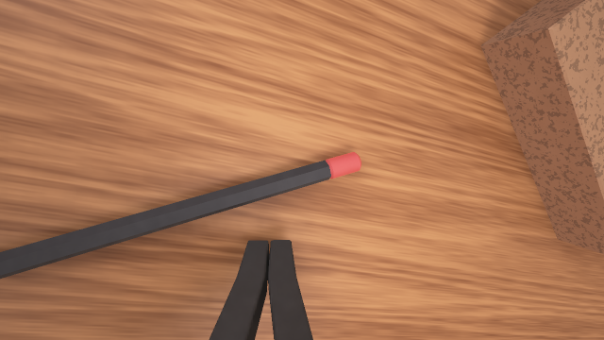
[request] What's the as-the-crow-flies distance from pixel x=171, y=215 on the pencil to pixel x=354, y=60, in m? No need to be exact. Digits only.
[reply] 0.09
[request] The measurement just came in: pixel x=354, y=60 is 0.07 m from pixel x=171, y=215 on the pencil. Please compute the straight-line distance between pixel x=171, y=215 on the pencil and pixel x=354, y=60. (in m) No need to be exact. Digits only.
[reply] 0.07
